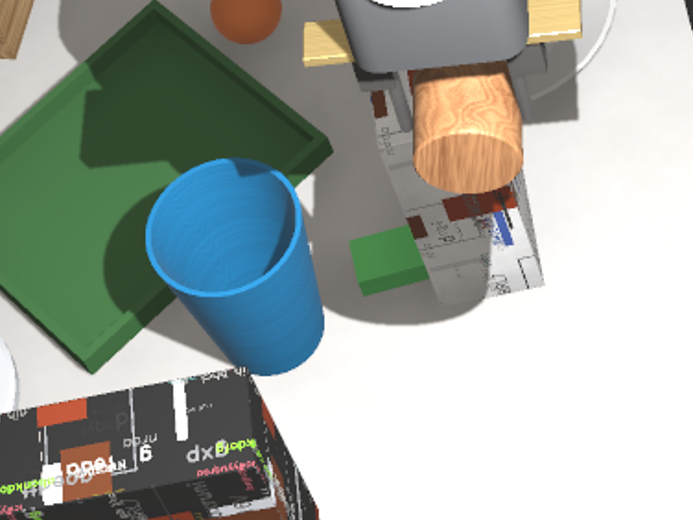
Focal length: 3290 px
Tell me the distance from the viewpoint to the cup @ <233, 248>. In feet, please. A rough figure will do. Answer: 6 feet
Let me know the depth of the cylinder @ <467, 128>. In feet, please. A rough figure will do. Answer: 5 feet
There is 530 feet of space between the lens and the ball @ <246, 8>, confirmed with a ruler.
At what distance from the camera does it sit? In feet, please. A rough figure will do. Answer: About 6 feet, going by the photo. Is 530 feet a typo?
